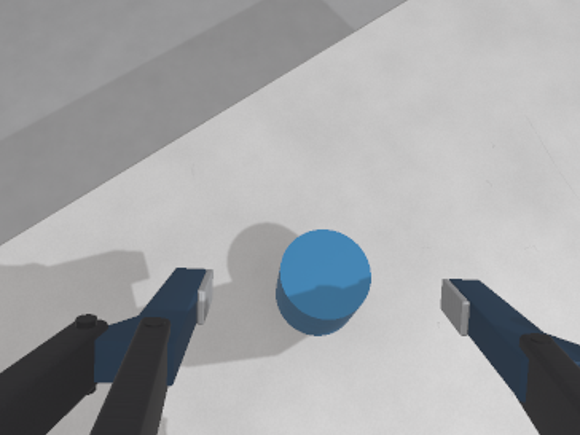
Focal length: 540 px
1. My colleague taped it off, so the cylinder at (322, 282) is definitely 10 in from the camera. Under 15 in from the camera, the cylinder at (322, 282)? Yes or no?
yes
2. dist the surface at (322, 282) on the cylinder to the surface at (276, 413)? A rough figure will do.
approx. 3 in
